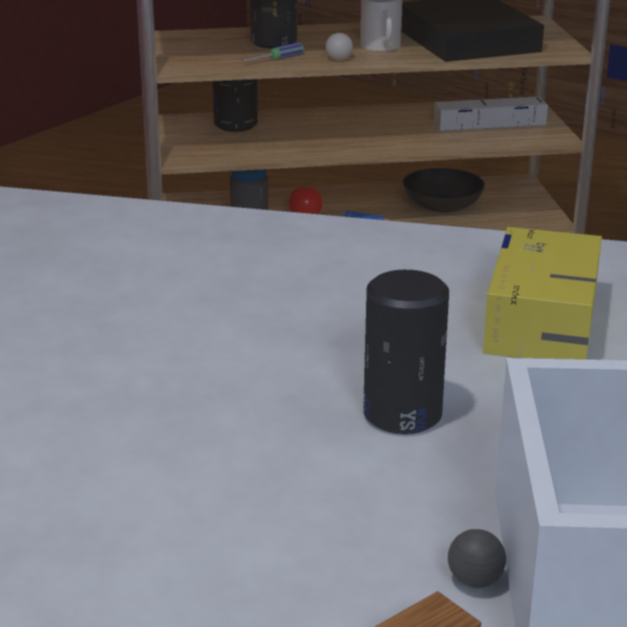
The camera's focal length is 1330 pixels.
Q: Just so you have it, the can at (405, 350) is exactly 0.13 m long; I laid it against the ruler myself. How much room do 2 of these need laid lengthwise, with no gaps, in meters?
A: 0.26 m.
